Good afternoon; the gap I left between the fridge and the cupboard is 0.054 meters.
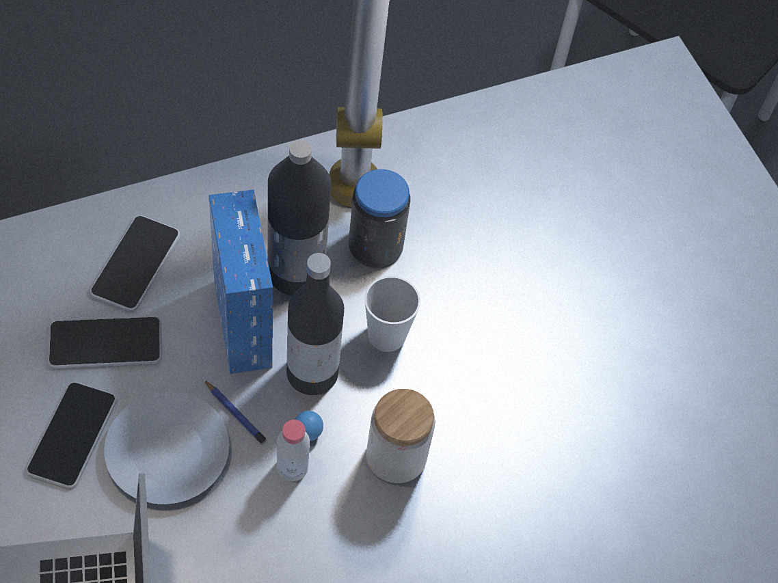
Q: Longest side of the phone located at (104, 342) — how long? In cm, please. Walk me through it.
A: Depth ≈ 196.4 cm
Endpoints: (48, 344), (160, 340)
Apparent size = √((160 − 48)² + (344 − 340)²) = 112 px
Focal length ≈ 1350 px
Real size = depth × apparent size ÷ focal length = 196.4 × 112 ÷ 1350 = 16.3 cm
